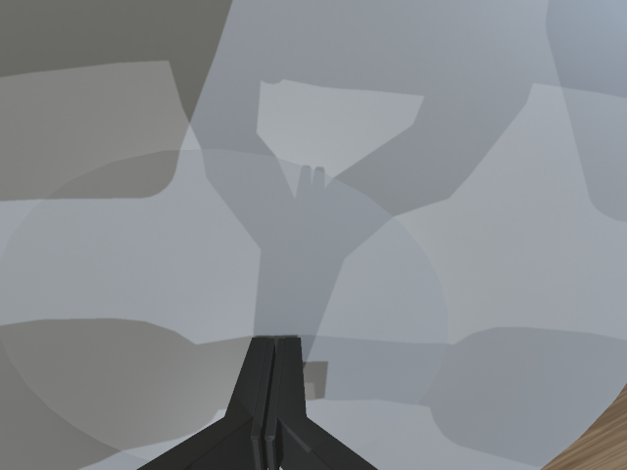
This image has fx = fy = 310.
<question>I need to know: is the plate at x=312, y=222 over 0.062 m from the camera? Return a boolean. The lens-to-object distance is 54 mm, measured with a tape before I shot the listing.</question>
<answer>false</answer>
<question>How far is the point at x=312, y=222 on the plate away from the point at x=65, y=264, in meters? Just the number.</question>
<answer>0.045</answer>
